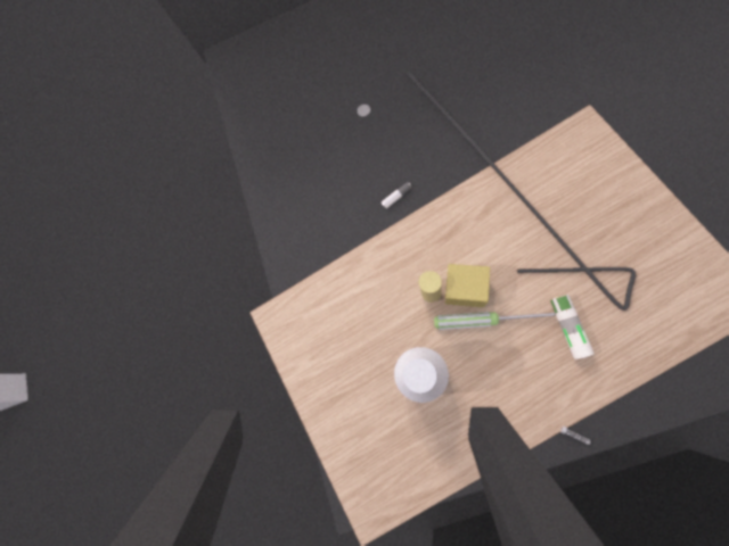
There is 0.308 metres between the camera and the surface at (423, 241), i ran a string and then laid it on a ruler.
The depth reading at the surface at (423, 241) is 0.308 metres.
